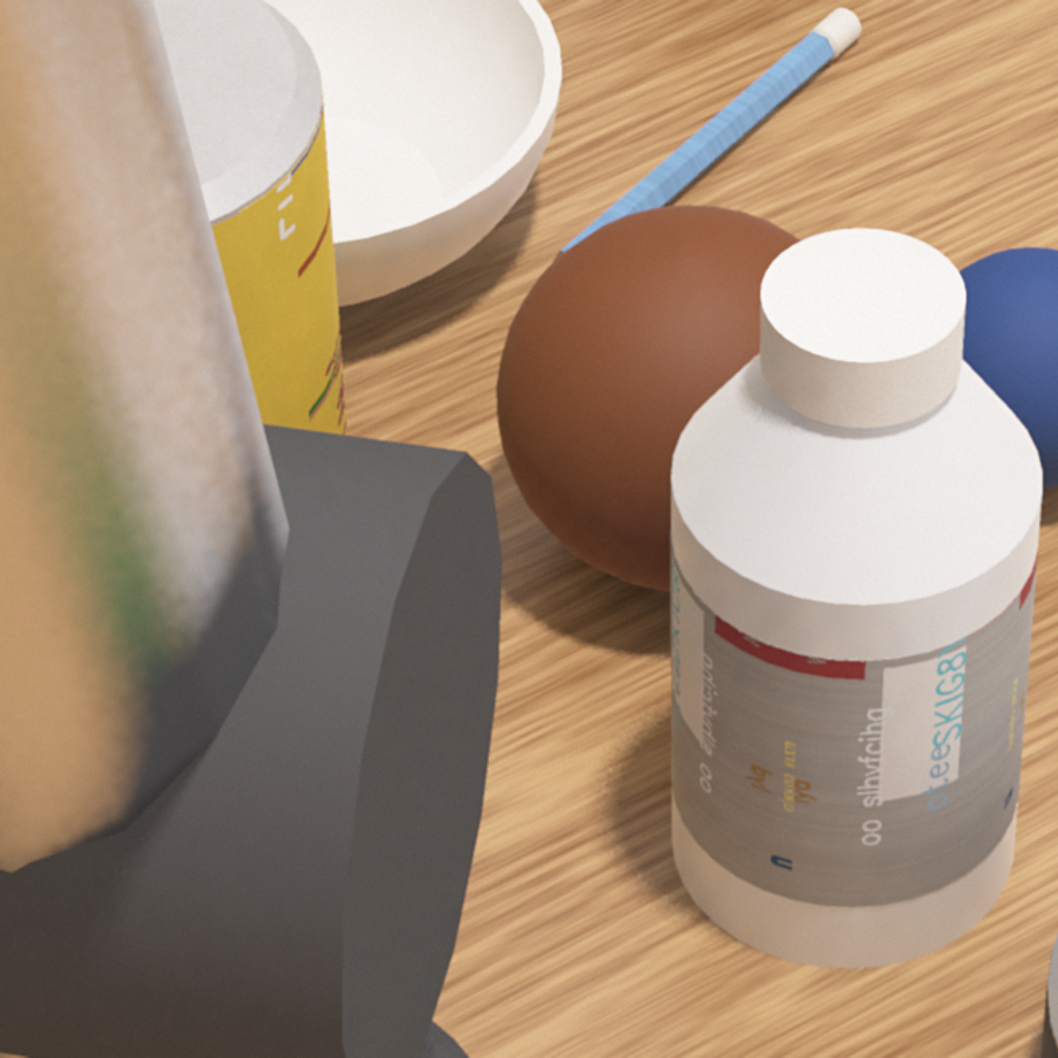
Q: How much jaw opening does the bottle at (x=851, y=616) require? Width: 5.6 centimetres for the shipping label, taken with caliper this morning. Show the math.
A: Depth ≈ 68.6 cm
Edge pixels: (671, 598), (1033, 598)
Span in the image = 1033 - 671 = 362 px
Focal length ≈ 4470 px
True span = depth × span in the image / focal length = 68.6 × 362 / 4470 = 5.6 cm
